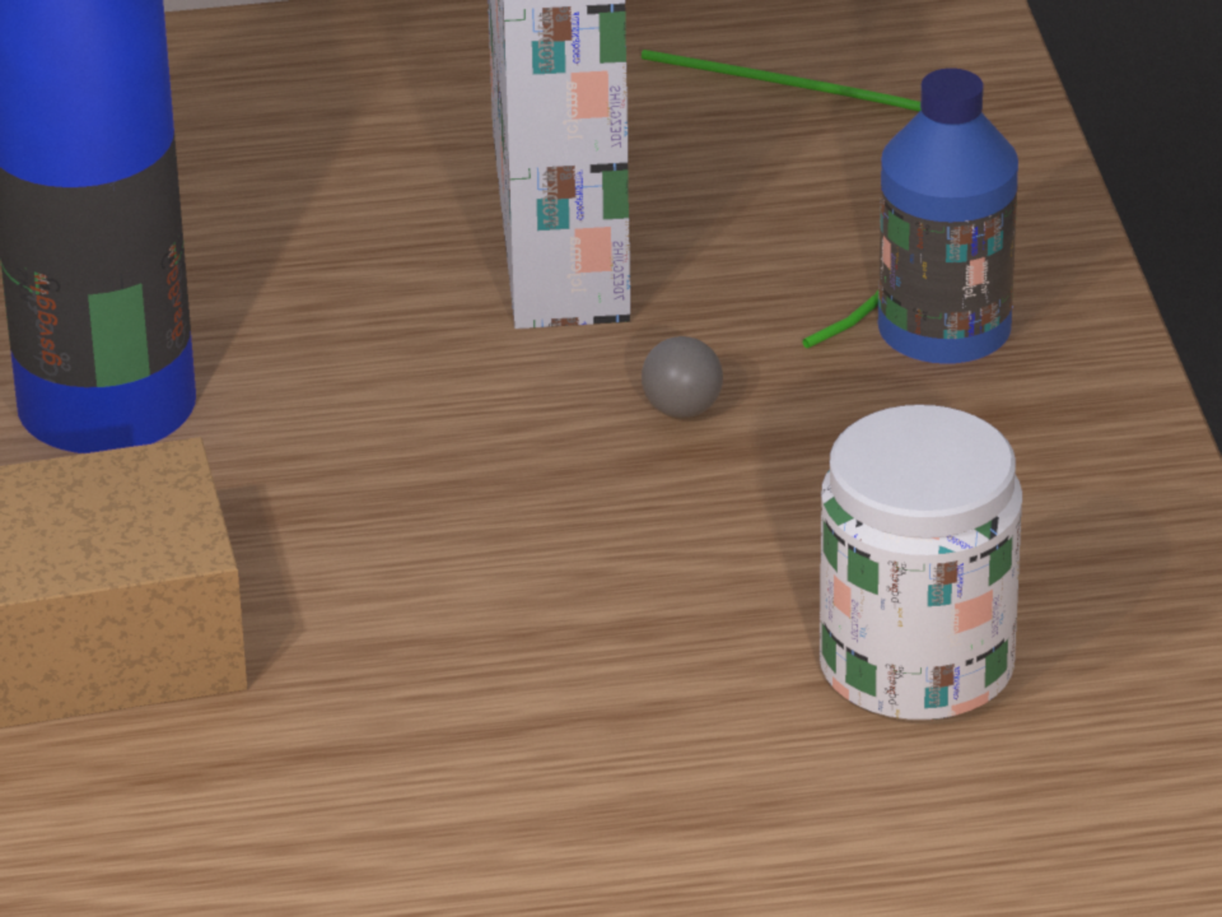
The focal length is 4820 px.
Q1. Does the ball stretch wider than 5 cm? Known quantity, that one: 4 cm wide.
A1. No

